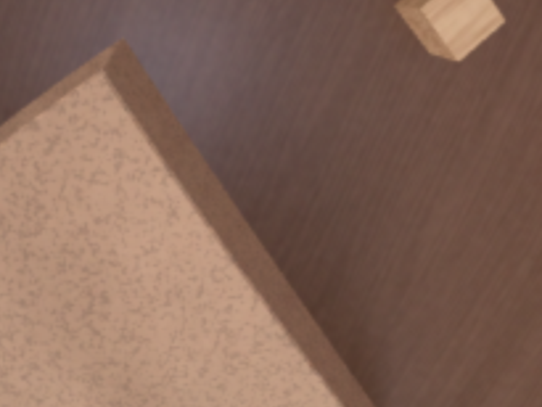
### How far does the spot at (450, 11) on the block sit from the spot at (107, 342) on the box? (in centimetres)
14.9 centimeters

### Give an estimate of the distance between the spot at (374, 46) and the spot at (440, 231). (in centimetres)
8.4 centimeters

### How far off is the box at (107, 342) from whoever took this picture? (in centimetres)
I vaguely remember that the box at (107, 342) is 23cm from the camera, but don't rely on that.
14 centimeters

